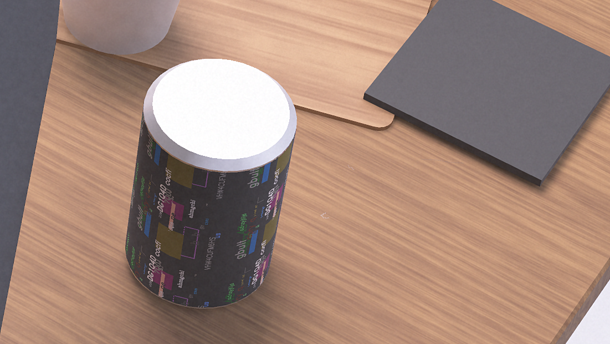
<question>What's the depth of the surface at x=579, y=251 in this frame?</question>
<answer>~141 cm</answer>
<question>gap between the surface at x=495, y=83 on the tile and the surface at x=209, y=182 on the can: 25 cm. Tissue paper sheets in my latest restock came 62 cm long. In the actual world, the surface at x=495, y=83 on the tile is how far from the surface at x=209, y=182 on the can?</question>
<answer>25 cm</answer>
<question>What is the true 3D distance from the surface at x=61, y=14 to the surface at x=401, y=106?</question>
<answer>~19 cm</answer>
